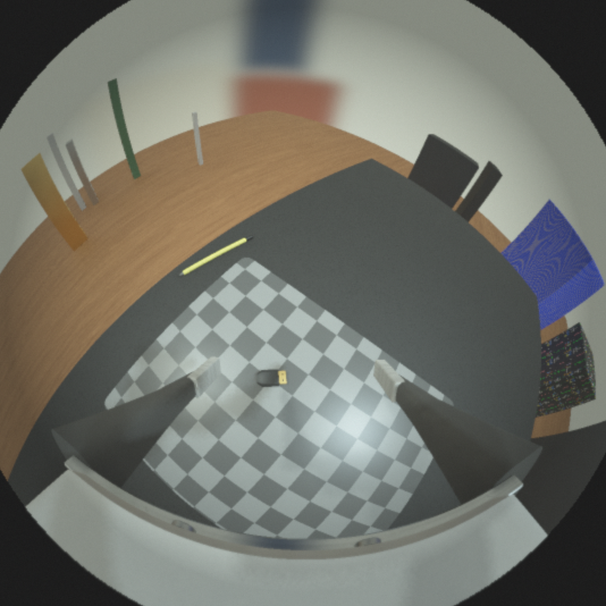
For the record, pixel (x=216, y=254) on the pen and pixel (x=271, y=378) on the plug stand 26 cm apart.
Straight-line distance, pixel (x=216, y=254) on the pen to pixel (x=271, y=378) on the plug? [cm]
26
